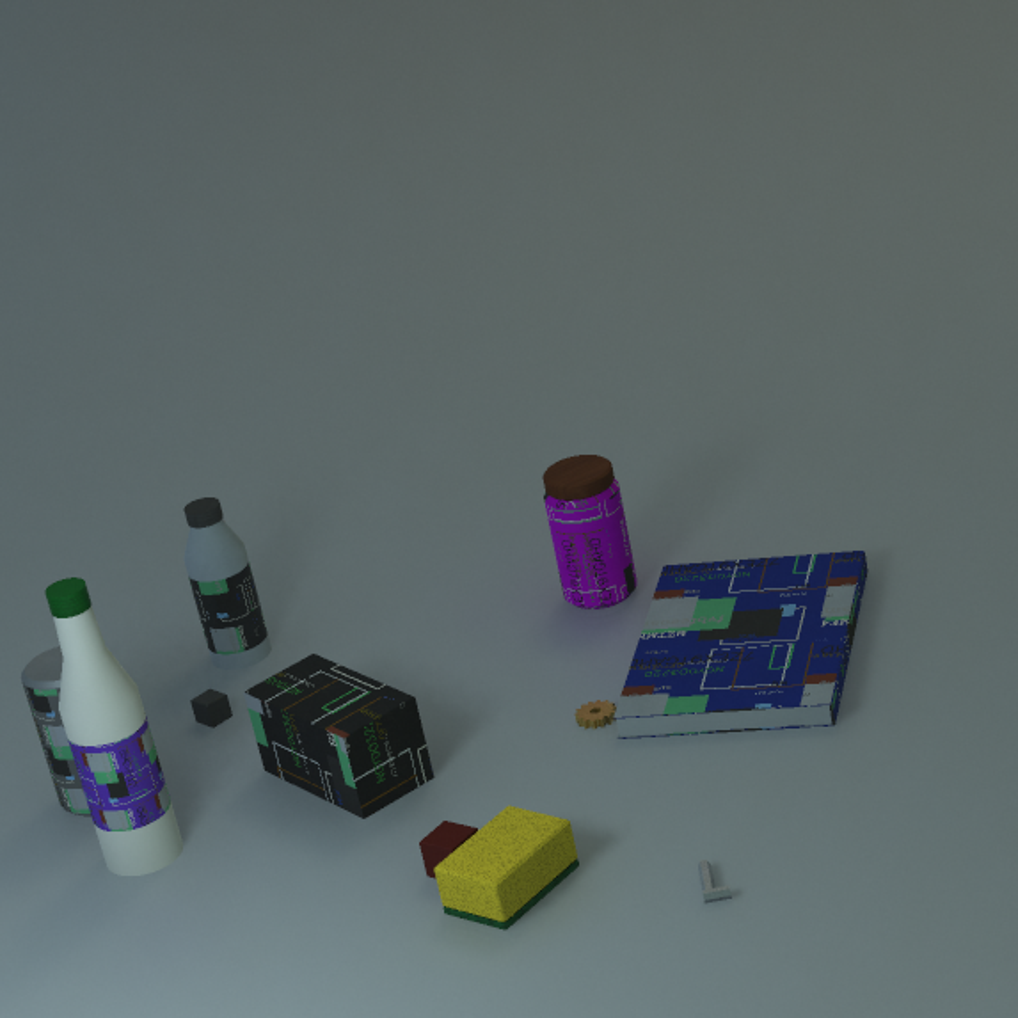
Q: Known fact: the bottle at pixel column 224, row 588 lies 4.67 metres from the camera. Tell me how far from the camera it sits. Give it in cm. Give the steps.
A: Distance from the camera = 467.0 cm, as given
So the depth is 467.0 cm.
